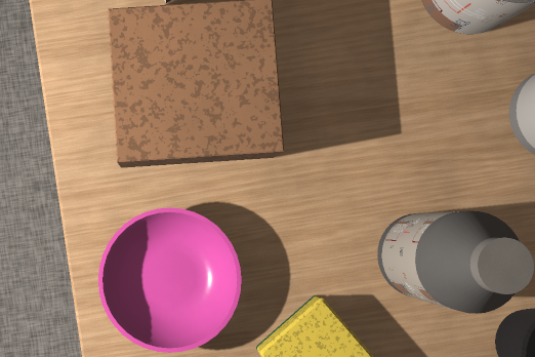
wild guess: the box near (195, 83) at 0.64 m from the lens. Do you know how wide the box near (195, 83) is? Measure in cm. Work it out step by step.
Distance from the camera ≈ 65.1 cm
Opposite edges: (113, 88), (277, 77)
Apparent size = √((277 − 113)² + (88 − 77)²) = 164 px
Focal length ≈ 980 px
Physical size = distance from the camera × apparent size / focal length = 65.1 × 164 / 980 = 10.9 cm
